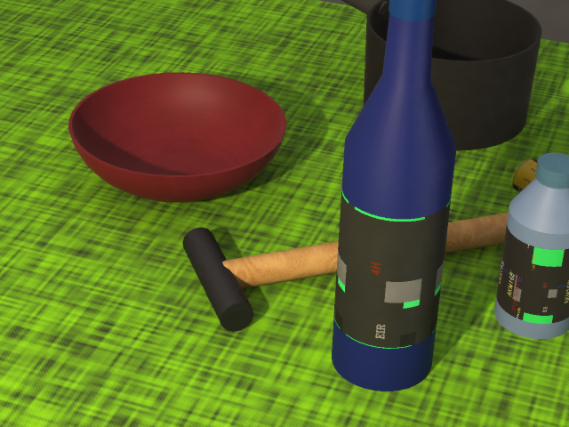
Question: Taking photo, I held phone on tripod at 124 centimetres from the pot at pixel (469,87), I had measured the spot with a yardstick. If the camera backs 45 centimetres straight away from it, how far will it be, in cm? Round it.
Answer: 169

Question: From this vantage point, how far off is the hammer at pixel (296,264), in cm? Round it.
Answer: 107

